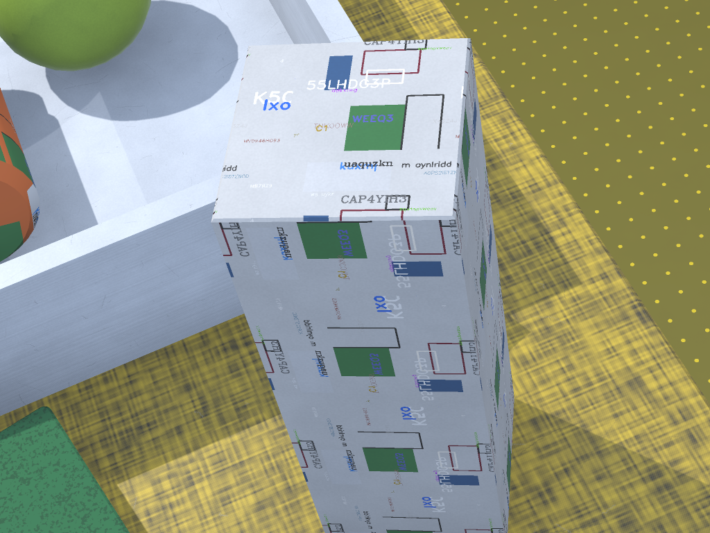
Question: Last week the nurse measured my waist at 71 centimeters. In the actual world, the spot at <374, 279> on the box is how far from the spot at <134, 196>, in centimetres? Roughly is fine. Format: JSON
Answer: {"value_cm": 29}

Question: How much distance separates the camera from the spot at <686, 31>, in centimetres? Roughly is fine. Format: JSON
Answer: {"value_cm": 155}

